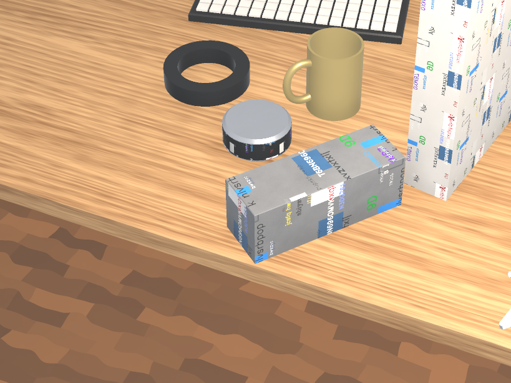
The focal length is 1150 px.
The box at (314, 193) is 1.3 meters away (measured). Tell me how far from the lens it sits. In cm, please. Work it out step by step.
Distance from the camera ≈ 130.0 cm (given)
So the depth is 130.0 cm.
